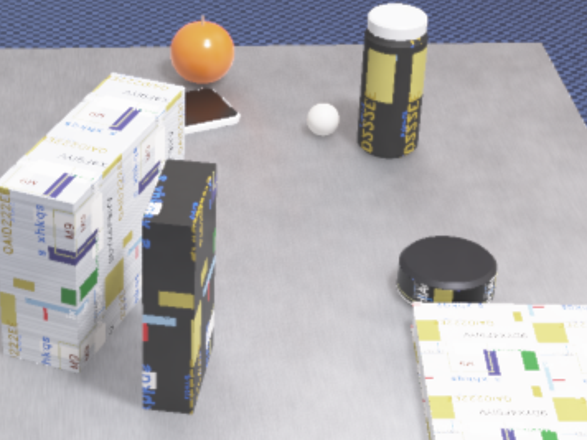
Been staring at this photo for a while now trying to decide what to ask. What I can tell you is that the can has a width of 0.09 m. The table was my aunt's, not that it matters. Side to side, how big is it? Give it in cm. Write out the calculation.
Real size = 9.0 cm, as given
So the width is 9.0 cm.
